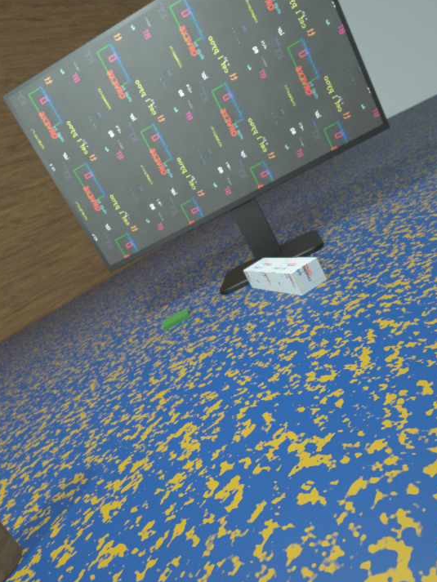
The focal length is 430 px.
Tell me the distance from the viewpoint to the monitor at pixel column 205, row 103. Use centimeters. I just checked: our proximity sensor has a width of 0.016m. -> around 79.8 centimeters
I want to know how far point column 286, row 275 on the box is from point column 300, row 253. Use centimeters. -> around 19.2 centimeters
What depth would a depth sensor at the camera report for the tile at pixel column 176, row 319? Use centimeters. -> around 80.9 centimeters
